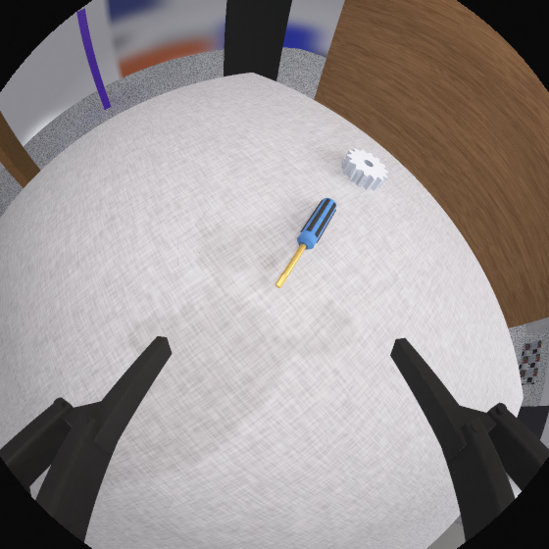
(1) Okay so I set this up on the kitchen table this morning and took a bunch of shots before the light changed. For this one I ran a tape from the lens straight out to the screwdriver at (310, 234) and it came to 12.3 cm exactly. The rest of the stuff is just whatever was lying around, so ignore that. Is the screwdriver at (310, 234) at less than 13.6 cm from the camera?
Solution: yes
